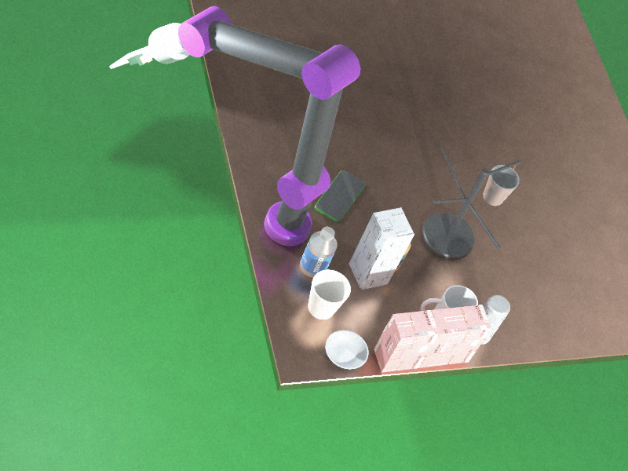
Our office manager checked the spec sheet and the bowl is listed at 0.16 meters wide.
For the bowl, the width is 0.16 meters.
